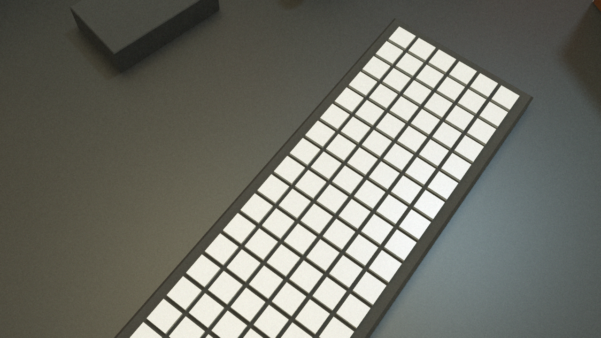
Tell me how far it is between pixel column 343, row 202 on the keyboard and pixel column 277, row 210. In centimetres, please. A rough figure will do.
My estimate is 5 cm.
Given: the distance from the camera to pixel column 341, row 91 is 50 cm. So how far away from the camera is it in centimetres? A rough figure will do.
Using the given value, 50 cm.
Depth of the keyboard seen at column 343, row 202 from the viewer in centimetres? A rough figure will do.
The depth is 45 cm.
